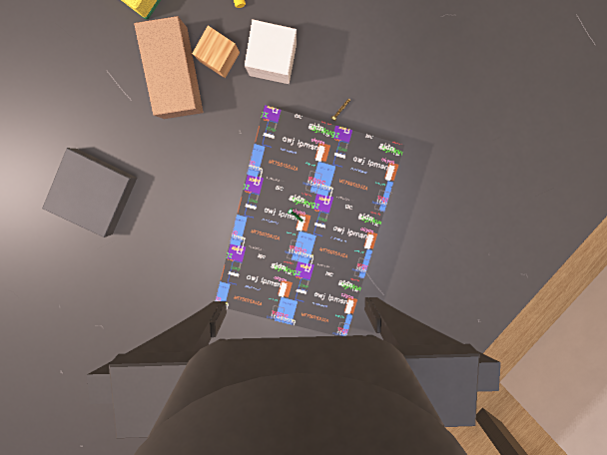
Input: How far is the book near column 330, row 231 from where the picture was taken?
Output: about 44 cm
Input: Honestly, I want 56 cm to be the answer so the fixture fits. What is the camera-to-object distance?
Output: about 44 cm
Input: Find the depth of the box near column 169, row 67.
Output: about 40.3 cm
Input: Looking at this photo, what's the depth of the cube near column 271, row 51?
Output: about 39.2 cm
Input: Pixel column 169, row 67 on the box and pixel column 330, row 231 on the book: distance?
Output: about 24.8 cm
